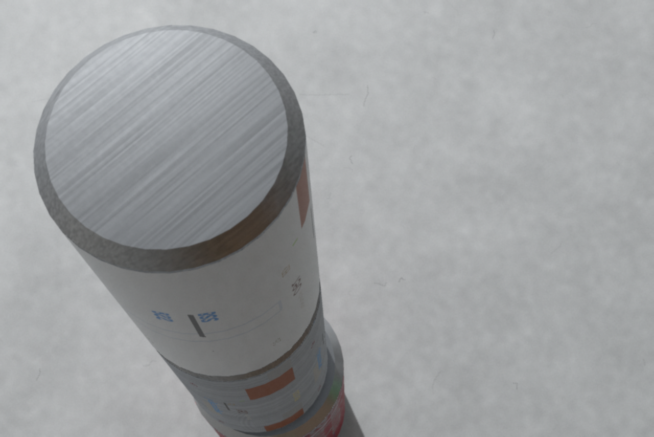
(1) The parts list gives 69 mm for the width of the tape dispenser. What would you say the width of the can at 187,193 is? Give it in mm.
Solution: Somewhere near 66 mm.
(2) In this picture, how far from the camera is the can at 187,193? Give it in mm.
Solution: 225 mm.
